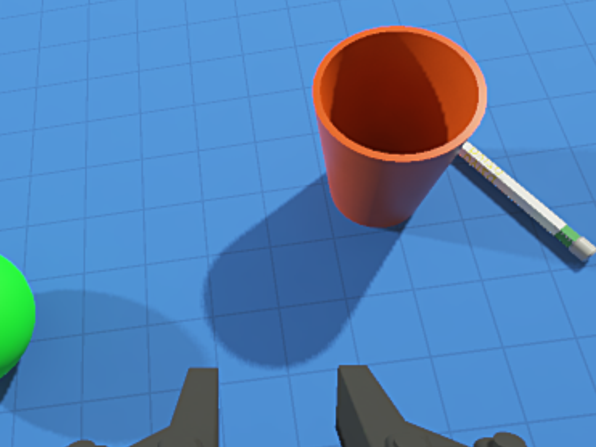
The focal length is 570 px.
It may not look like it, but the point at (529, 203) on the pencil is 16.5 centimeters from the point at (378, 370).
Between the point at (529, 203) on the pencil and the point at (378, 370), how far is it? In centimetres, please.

16.5 centimeters

